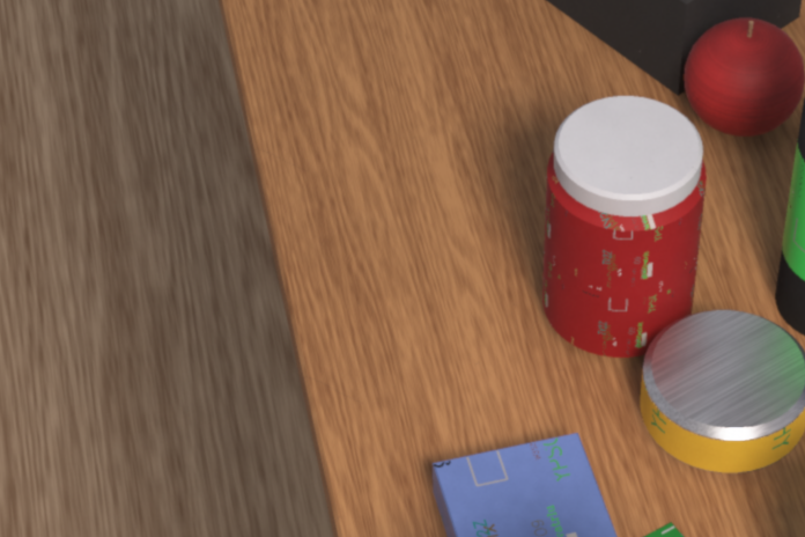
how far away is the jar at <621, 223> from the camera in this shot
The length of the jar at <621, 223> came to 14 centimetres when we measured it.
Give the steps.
Real size = 14.0 cm (your figure)
Endpoints: (615, 357), (631, 96)
Size in the image = sqrt((631 - 615)^2 + (357 - 96)^2) = 261 px
Focal length: about 2340 px
Depth = focal length * real size / size in the image = 2340 * 14.0 / 261 = 125.5 cm
